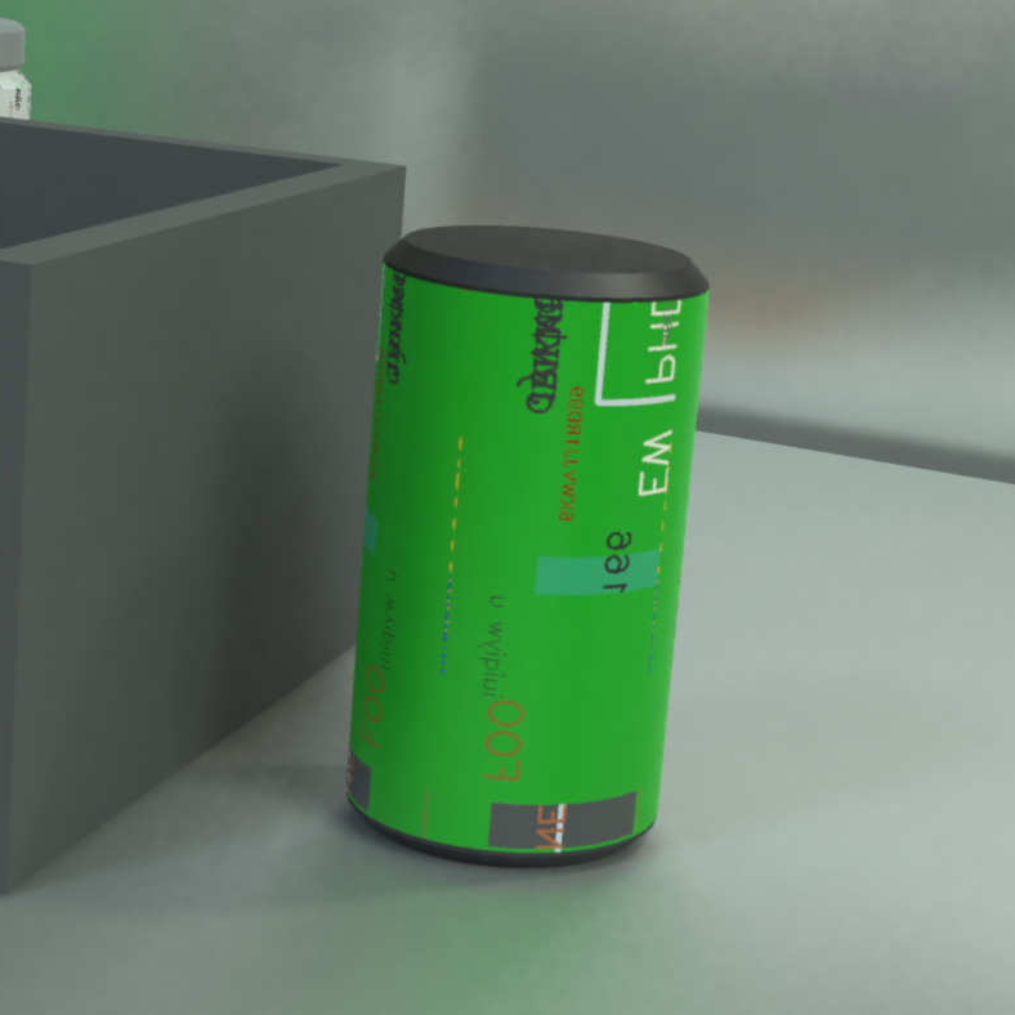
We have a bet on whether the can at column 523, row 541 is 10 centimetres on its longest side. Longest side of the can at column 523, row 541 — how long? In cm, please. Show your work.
Depth ≈ 55.8 cm
Edge pixels: (488, 866), (550, 229)
Size in pixels = √((550 − 488)² + (866 − 229)²) = 640 px
Focal length ≈ 2750 px
Physical size = depth × size in pixels ÷ focal length = 55.8 × 640 ÷ 2750 = 13.0 cm
